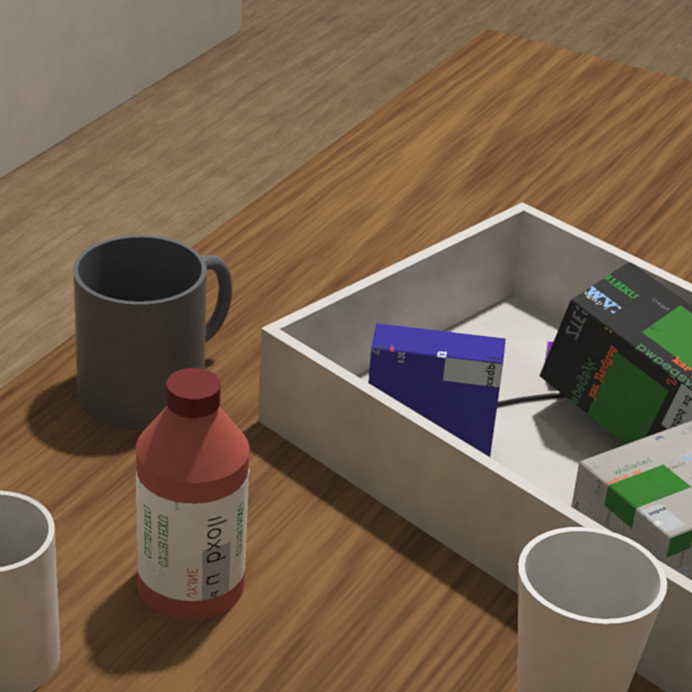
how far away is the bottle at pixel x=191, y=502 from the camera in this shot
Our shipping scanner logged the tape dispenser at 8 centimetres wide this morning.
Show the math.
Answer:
Actual size ≈ 6.3 cm
Endpoints: (136, 494), (247, 494)
Size in the image = 247 − 136 = 111 px
Focal length ≈ 1740 px
Depth = focal length × actual size ÷ size in the image = 1740 × 6.3 ÷ 111 = 98.8 cm
